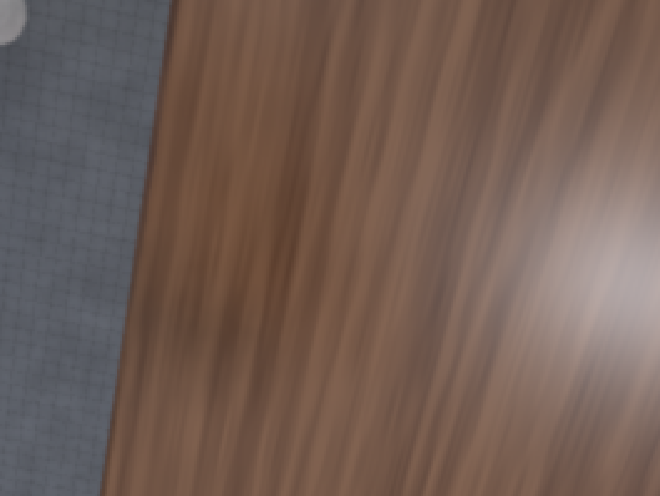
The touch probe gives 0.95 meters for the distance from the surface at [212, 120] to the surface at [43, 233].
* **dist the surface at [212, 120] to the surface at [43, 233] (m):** 0.95
